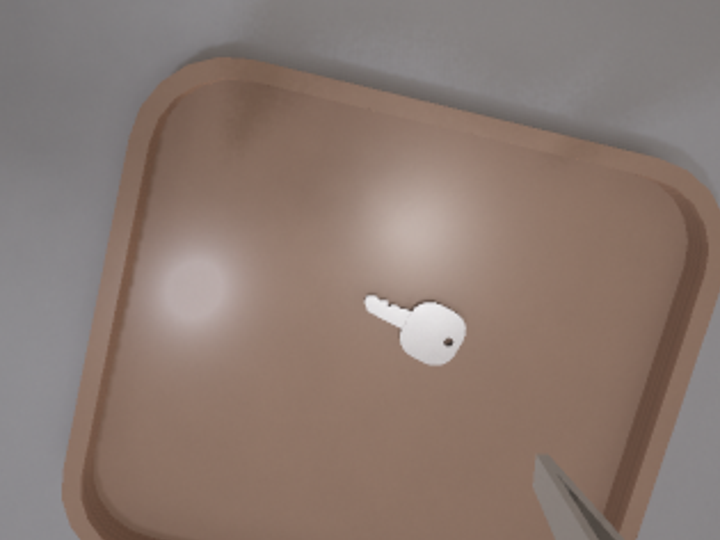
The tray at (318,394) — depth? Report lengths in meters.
0.263 m
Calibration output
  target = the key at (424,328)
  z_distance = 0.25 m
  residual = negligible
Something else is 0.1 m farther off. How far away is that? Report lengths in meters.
0.35 m
